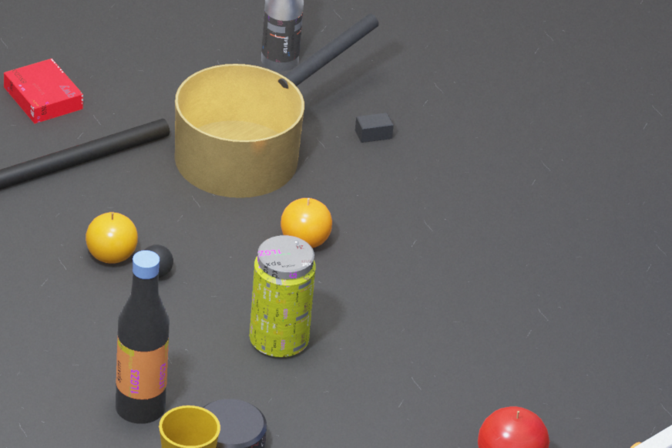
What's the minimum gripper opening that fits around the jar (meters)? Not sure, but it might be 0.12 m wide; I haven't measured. 0.07 m
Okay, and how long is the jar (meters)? 0.15 m
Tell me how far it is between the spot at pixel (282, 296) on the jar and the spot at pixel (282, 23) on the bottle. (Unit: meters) 0.6 m
